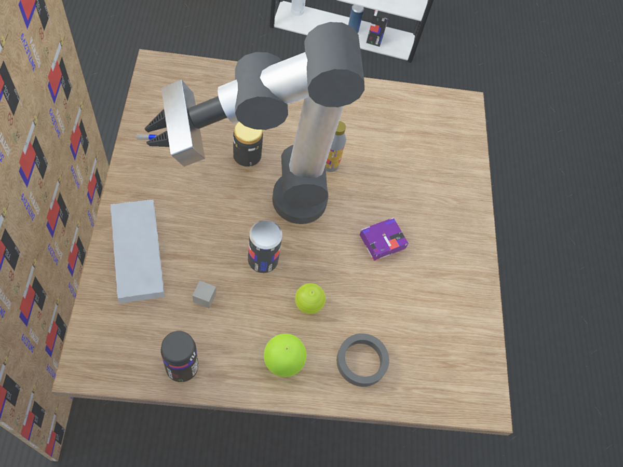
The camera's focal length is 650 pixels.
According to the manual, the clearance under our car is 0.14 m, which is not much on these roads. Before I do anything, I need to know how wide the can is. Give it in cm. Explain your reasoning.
Distance from the camera ≈ 129.1 cm
Endpoints: (249, 245), (280, 247)
Size in pixels = √((280 - 249)² + (247 - 245)²) = 31 px
Physical size = distance from the camera × size in pixels / focal length = 129.1 × 31 / 650 = 6.2 cm
